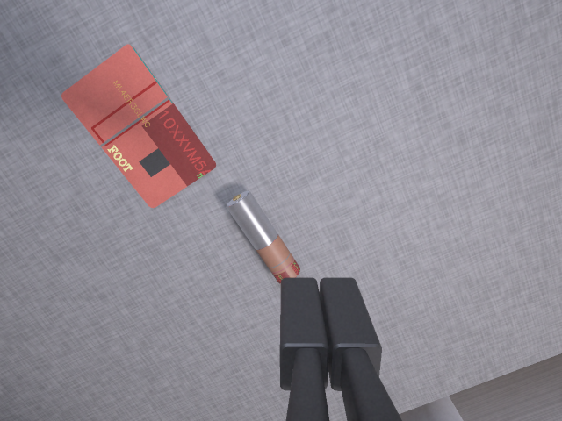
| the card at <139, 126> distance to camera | 21.7 cm |
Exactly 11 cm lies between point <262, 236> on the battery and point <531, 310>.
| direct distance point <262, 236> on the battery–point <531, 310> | 11 cm |
